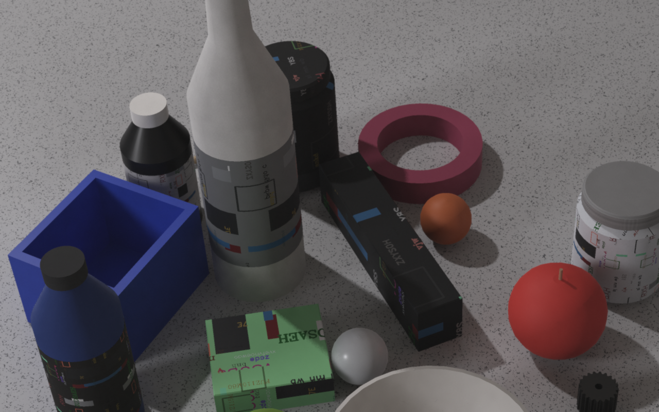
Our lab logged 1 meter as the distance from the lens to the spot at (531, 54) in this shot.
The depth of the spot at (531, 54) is 1 meter.
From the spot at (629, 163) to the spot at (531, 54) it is 0.225 meters.
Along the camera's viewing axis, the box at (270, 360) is 0.765 meters out.
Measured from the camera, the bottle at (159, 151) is 0.826 meters away.
